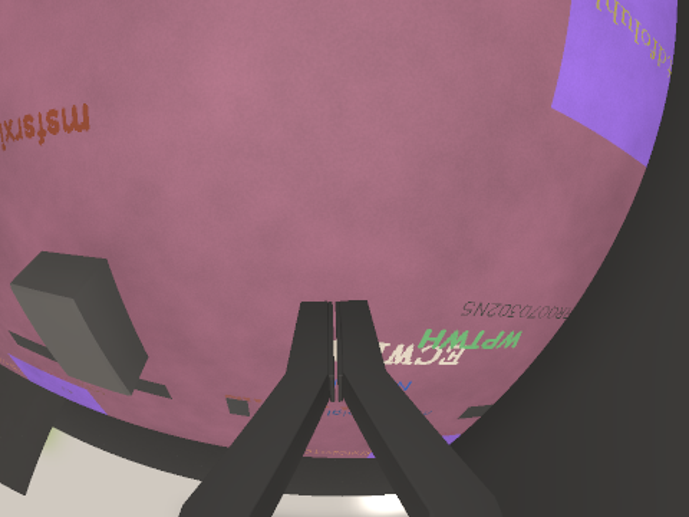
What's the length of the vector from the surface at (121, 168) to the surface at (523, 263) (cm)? Roughly 14.9 cm.
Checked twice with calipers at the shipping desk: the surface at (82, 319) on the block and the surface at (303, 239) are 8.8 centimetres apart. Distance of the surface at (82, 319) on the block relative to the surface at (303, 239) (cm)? I get 8.8 cm.
